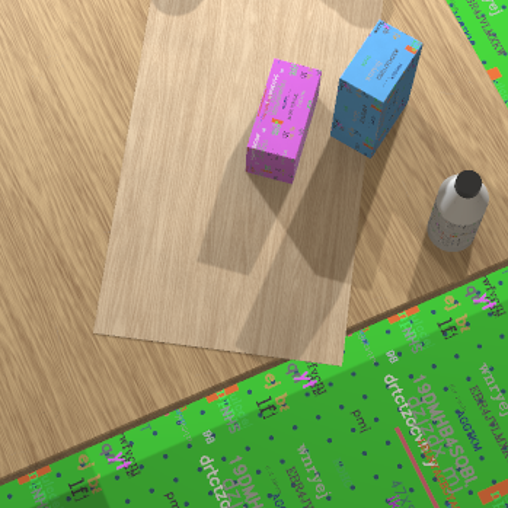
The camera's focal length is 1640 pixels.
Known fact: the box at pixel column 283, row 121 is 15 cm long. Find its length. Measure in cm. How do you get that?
Actual size = 15.0 cm (given)
Answer: 15.0 cm
